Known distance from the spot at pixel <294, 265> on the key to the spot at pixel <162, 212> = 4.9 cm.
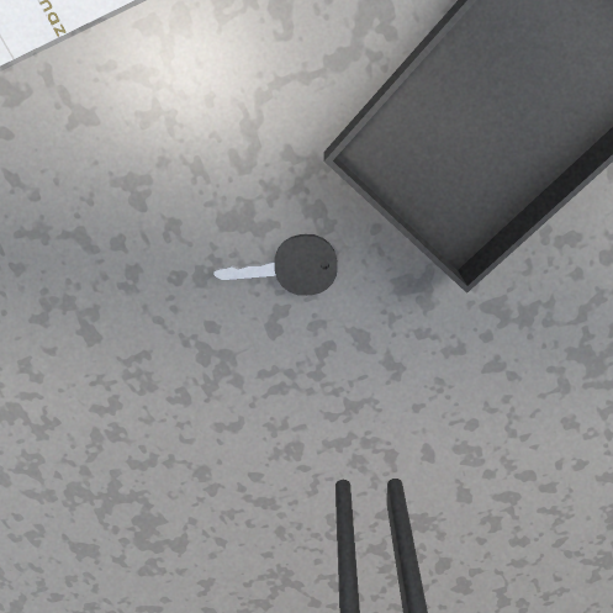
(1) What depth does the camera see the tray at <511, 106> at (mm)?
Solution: Approx. 169 millimetres.
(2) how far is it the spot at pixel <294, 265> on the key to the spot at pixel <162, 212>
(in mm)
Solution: 49 millimetres.
